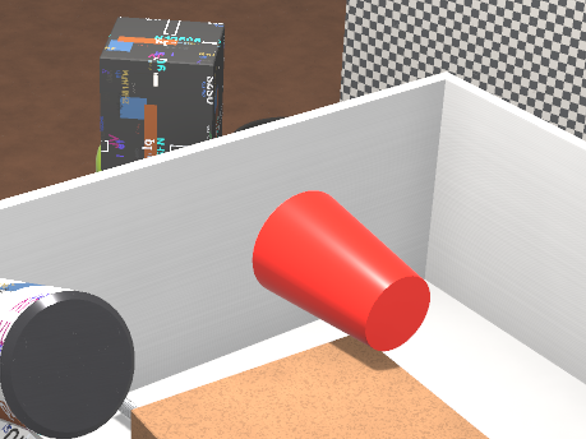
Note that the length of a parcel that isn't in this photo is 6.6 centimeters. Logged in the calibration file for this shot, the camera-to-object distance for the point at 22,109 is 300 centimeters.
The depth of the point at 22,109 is 300 centimeters.
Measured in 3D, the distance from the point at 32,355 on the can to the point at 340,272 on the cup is 22.4 centimeters.
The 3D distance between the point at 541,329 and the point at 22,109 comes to 208.8 centimeters.
